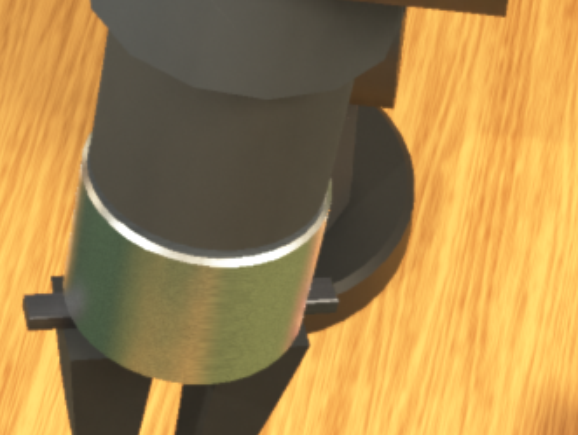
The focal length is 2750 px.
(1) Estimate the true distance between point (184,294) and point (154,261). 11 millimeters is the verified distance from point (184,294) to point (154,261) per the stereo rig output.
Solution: 11 millimeters
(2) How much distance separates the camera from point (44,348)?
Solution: about 1081 millimeters
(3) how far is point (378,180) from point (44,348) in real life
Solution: about 148 millimeters
